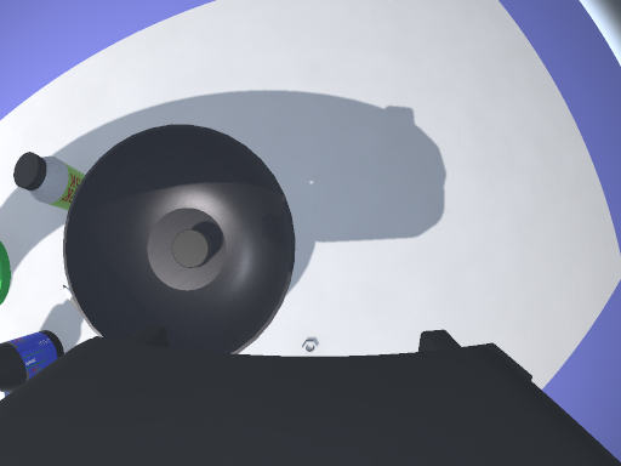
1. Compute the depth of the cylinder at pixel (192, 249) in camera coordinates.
0.265 meters
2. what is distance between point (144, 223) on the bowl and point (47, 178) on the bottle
0.108 meters
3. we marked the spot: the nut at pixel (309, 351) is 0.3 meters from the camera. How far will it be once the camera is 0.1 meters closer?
0.2 meters
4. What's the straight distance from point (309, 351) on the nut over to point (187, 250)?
0.154 meters
